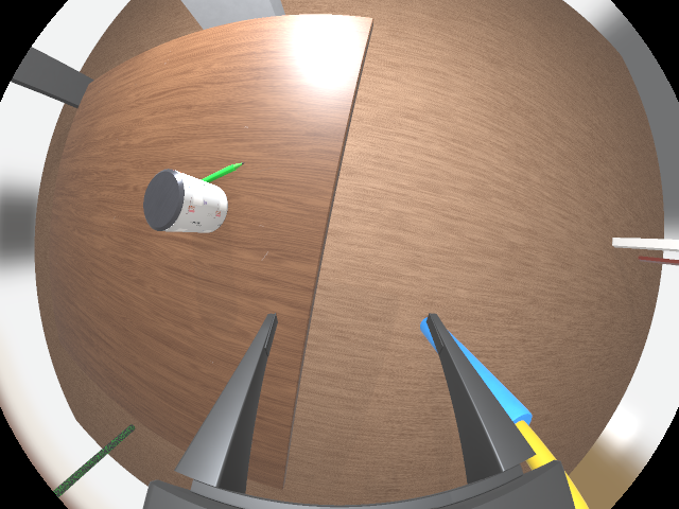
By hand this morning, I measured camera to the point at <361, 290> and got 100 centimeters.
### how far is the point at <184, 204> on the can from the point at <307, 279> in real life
18.6 centimeters

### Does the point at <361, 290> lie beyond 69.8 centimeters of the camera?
Yes

